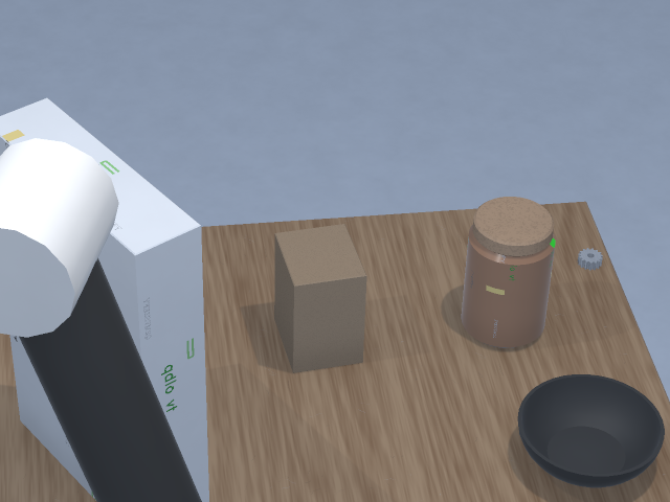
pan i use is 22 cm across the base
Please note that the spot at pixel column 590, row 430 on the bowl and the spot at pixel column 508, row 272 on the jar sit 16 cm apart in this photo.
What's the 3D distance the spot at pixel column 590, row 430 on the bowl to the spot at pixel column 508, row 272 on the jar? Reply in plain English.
The 3D distance between the spot at pixel column 590, row 430 on the bowl and the spot at pixel column 508, row 272 on the jar comes to 16 cm.
